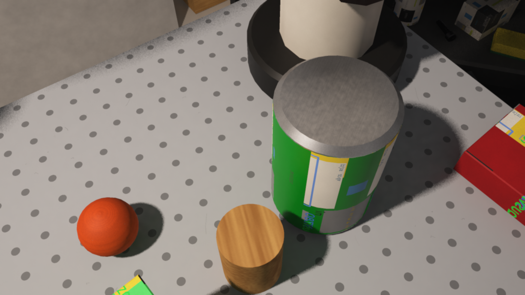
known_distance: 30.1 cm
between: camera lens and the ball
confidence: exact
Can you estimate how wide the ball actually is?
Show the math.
Distance ≈ 30.1 cm (as stated)
Edges: (77, 227), (138, 227)
Span in pixels = 138 - 77 = 61 px
Focal length ≈ 460 px
True span = distance · span in pixels / focal length = 30.1 · 61 / 460 = 4.0 cm
